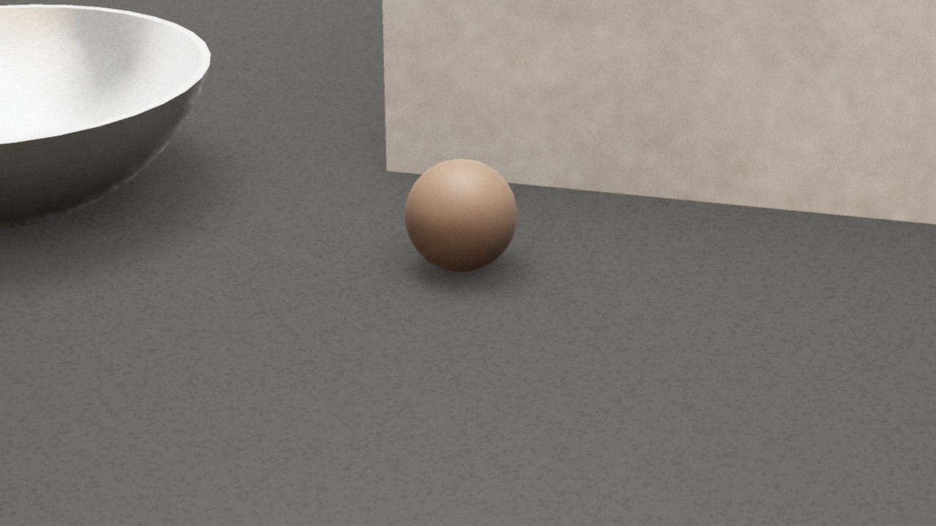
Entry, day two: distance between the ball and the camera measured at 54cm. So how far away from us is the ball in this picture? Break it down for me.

Distance ≈ 54.0 cm (from the question)
So the depth is 54.0 cm.
